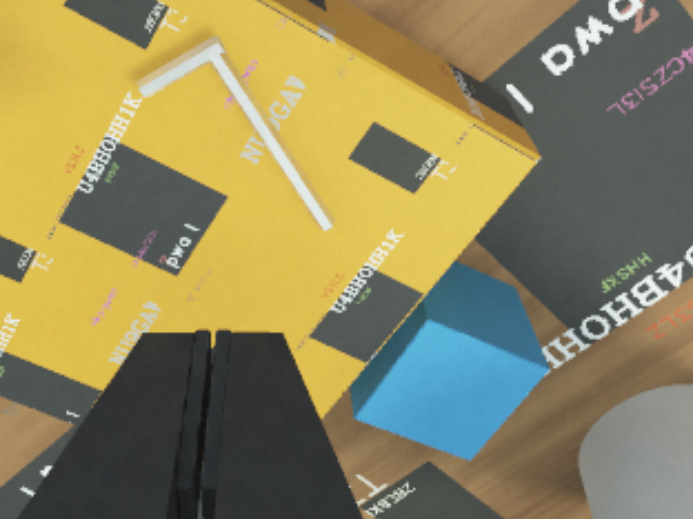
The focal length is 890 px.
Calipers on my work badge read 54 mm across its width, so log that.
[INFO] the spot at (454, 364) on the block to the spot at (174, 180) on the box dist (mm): 73
